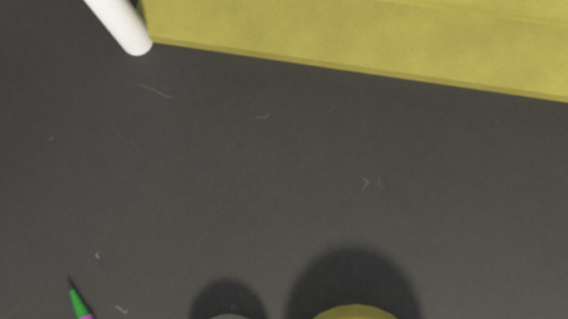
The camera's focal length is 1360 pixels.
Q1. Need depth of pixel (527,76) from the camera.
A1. 0.741 metres

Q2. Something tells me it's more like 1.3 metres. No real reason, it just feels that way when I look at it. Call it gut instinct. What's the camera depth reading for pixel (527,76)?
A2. 0.741 metres

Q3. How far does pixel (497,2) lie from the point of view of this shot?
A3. 0.587 metres

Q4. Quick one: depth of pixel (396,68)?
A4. 0.747 metres

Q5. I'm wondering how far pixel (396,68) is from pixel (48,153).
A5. 0.199 metres

